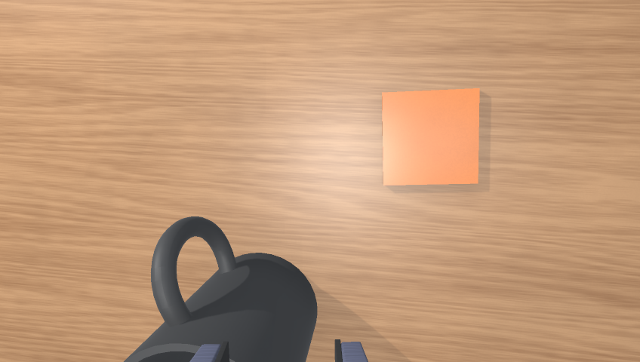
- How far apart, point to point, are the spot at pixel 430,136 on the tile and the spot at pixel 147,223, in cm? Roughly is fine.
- 18 cm
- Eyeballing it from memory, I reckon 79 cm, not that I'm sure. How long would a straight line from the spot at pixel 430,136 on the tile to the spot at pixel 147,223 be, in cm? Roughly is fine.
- 18 cm
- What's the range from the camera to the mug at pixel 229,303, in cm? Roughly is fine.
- 18 cm
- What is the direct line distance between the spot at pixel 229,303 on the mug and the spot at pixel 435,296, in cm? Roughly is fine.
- 12 cm
